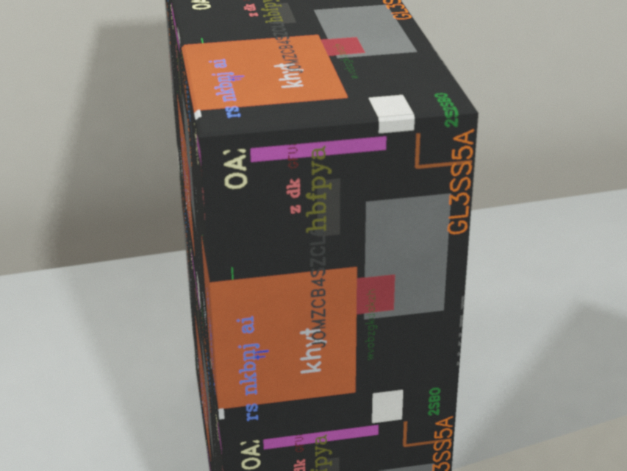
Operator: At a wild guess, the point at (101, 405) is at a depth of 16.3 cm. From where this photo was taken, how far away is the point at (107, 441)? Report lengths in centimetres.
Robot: 46.8
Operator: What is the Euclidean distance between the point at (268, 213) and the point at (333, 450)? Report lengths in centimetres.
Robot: 8.3
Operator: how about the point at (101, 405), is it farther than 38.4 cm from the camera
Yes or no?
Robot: yes
